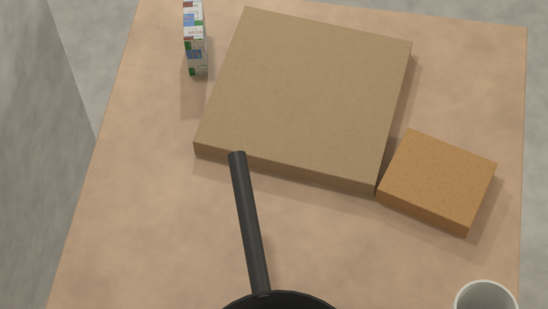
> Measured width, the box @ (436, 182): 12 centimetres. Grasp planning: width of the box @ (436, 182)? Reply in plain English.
12 centimetres, going by the figure you gave.
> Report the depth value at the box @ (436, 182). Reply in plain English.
113.6 centimetres from the camera.
